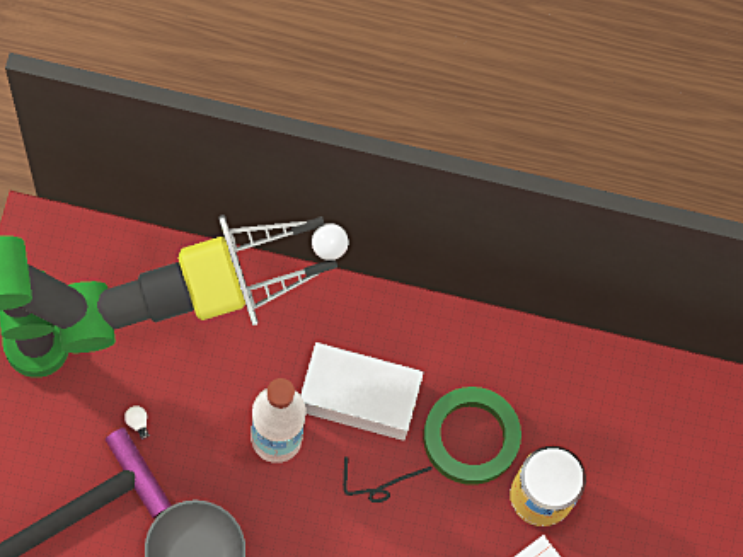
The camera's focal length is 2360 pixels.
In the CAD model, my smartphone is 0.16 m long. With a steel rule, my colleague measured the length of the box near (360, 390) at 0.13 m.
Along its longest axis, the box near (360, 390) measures 0.13 m.
